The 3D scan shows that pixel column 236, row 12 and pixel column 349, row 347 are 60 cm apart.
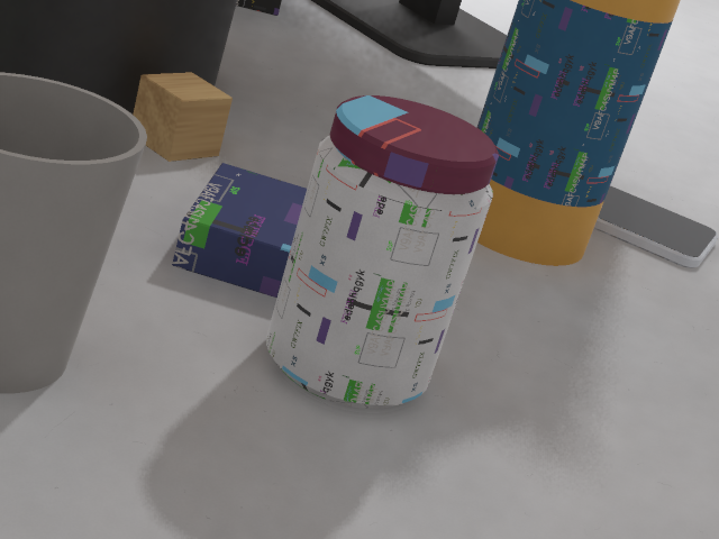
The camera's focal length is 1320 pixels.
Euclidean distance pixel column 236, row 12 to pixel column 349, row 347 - 60 cm
